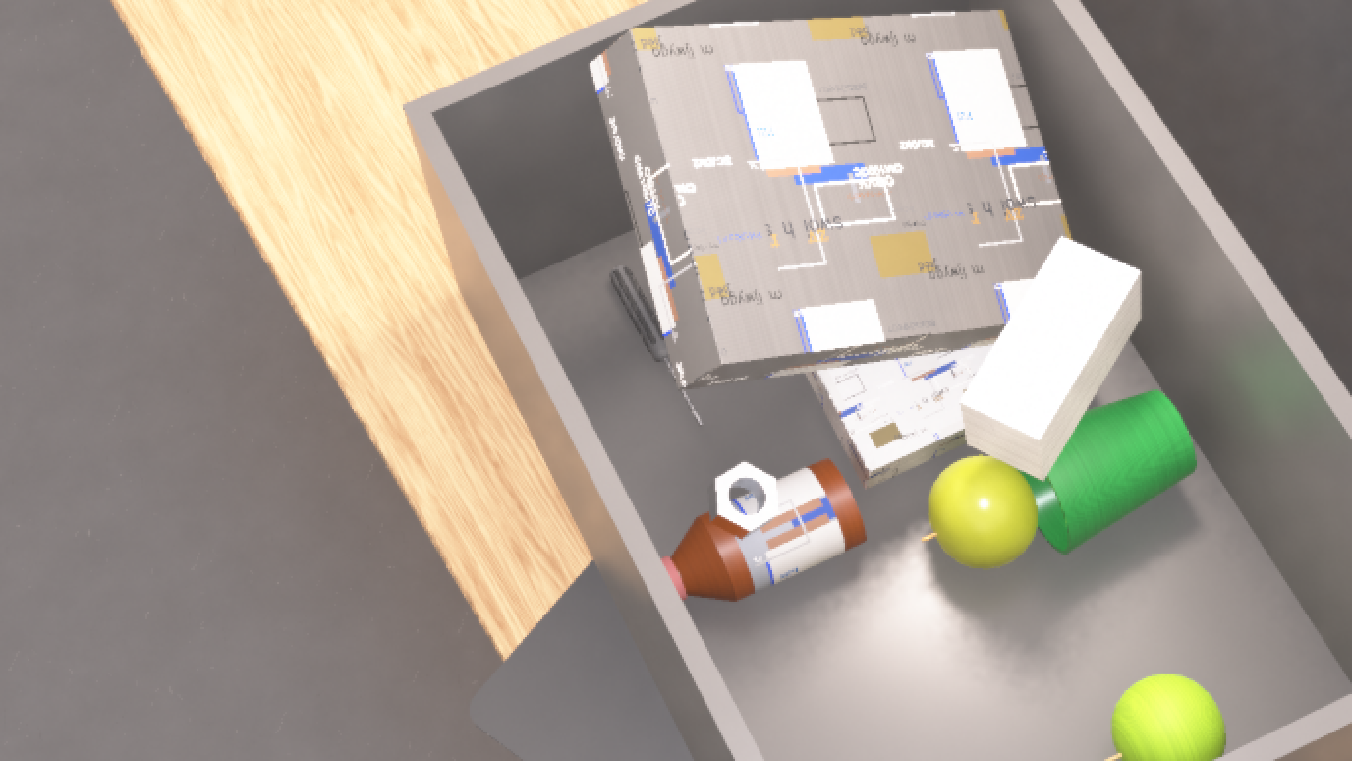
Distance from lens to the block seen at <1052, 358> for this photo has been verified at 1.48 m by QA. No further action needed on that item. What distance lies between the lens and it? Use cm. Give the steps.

Distance ~ 148.0 cm (from the question)
So the depth is 148.0 cm.
